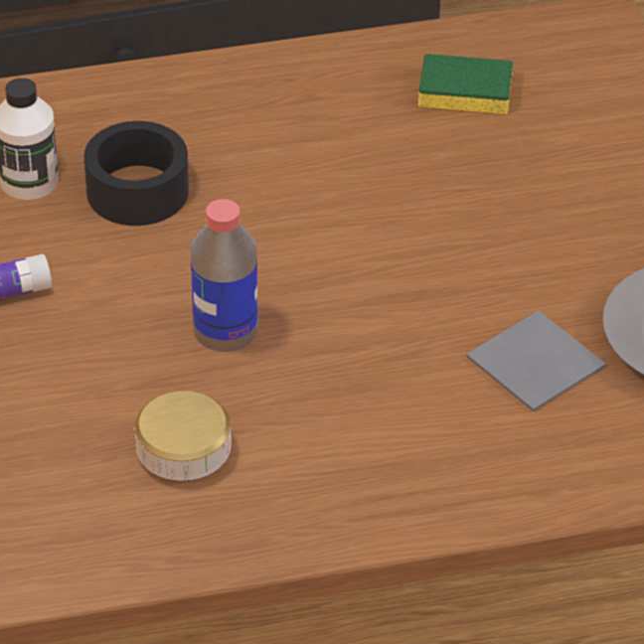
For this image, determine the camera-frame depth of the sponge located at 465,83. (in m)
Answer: Estimated at 2.67 m.
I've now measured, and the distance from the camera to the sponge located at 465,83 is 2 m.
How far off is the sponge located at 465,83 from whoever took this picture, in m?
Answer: It's 2 m, as stated.
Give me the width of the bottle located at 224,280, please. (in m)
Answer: 0.04 m wide.
